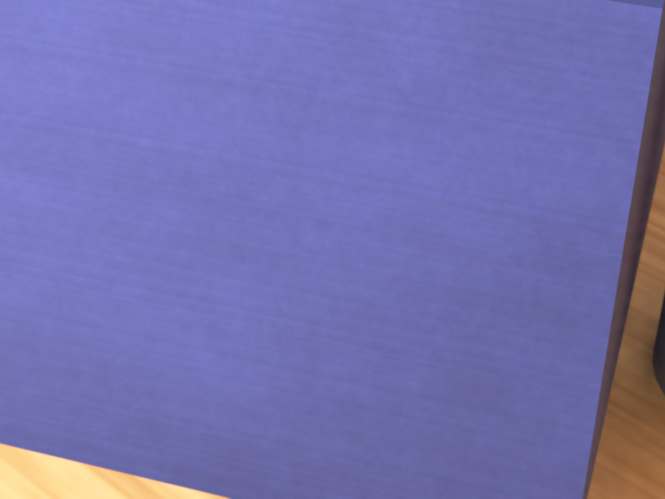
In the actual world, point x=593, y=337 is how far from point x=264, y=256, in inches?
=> That's roughly 3 inches.
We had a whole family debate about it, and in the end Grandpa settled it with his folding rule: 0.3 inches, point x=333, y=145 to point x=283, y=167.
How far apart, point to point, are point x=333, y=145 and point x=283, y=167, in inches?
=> That's given as 0.3 inches.
